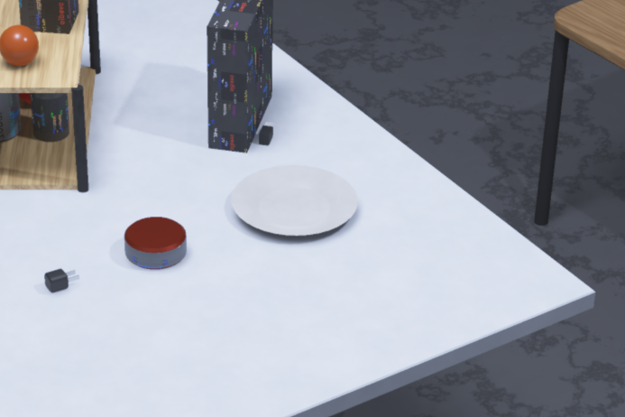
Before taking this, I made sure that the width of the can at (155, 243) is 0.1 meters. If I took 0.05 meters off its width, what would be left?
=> It works out to 0.05 meters.
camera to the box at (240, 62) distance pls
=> The depth is 3.35 meters.
